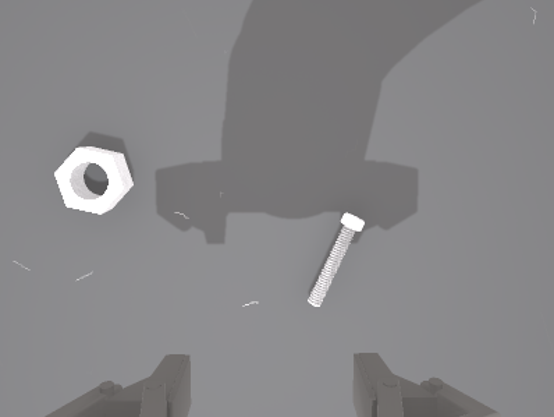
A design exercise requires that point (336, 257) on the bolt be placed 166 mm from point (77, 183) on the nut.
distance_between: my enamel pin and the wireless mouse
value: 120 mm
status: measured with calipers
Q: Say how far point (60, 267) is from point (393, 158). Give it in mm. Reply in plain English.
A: The 3D distance between point (60, 267) and point (393, 158) comes to 201 millimetres.
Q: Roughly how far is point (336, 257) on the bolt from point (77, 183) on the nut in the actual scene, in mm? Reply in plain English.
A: Going straight from point (336, 257) on the bolt to point (77, 183) on the nut covers 148 millimetres.
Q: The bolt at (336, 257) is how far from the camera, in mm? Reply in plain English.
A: The z-distance from the camera to the bolt at (336, 257) is 246 millimetres.
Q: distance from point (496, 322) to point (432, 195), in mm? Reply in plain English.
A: The vector from point (496, 322) to point (432, 195) has a length of 86 millimetres.
